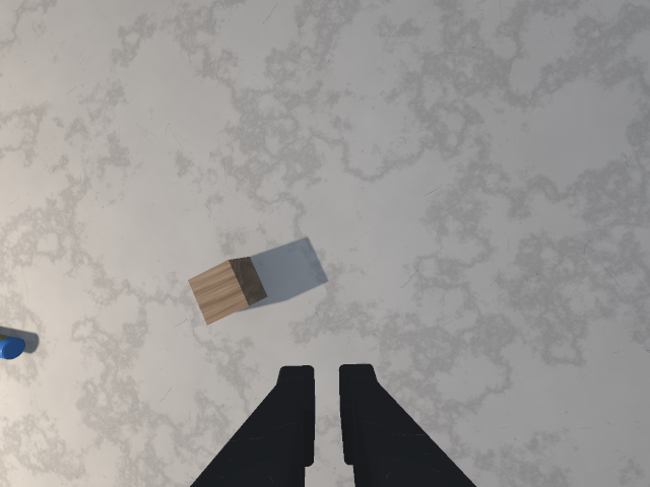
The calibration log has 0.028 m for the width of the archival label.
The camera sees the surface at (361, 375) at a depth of 0.101 m.
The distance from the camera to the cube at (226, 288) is 0.227 m.
